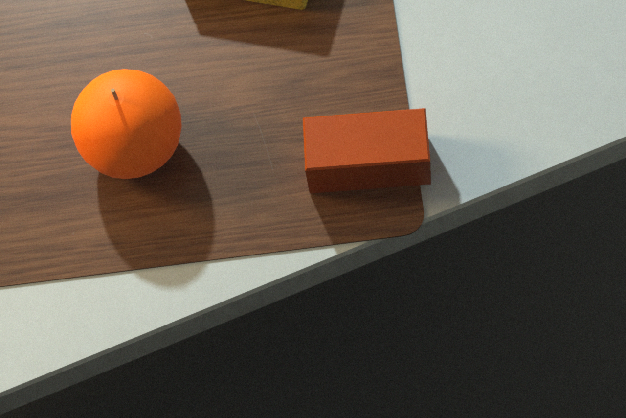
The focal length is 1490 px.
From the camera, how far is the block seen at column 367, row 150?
0.904 m
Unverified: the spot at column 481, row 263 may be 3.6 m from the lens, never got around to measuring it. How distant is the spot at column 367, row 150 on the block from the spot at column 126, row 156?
0.146 m
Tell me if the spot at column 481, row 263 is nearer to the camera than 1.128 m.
no
